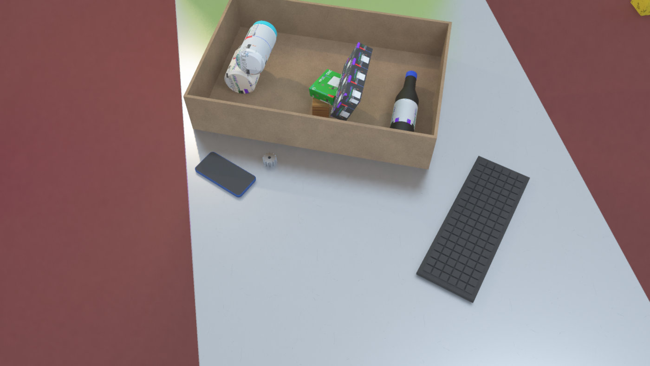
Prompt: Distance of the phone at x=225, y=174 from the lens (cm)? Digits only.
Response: 134.1

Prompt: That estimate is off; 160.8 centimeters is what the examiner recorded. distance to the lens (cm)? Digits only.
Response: 160.8

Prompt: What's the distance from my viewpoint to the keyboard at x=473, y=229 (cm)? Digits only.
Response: 150.2

